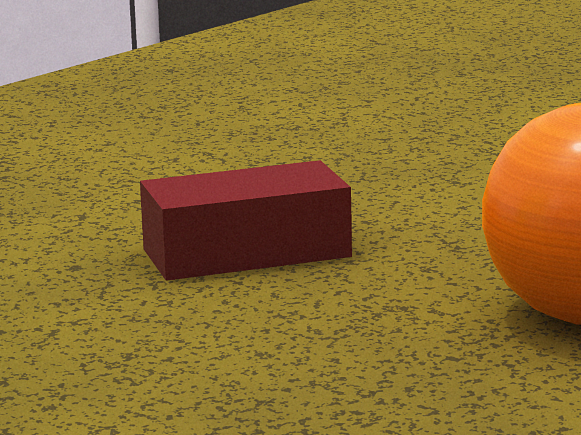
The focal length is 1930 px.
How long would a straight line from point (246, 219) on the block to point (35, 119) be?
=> about 21.5cm
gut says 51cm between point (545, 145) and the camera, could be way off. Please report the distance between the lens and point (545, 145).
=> about 55.4cm
